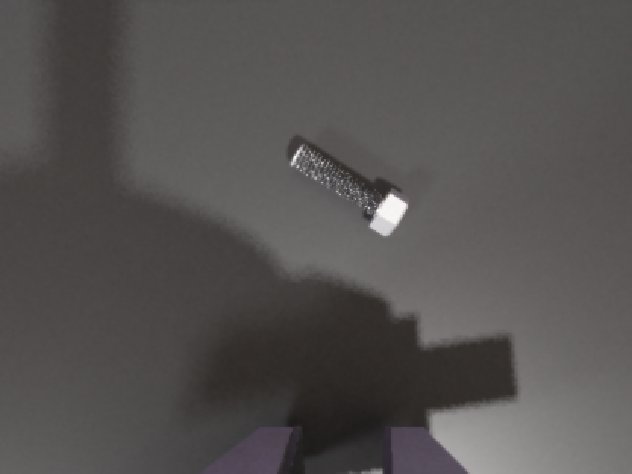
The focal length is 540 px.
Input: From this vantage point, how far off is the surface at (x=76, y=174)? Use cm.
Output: 12.9 cm
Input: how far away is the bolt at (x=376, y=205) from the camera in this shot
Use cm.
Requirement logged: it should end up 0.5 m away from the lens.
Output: 12.5 cm
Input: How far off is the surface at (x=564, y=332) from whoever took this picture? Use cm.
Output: 13.1 cm
